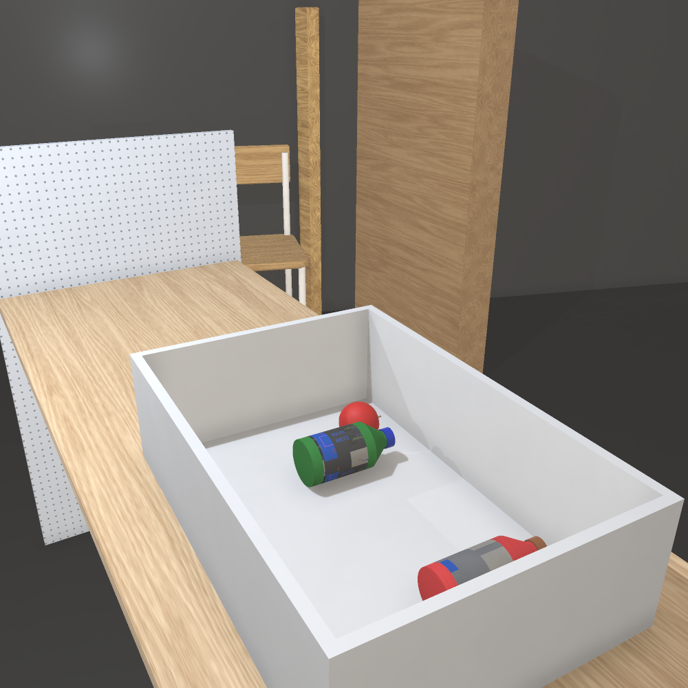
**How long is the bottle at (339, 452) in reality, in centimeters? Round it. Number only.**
15

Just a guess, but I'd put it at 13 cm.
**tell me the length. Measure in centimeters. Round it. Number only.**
15

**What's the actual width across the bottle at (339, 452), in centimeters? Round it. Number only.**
7

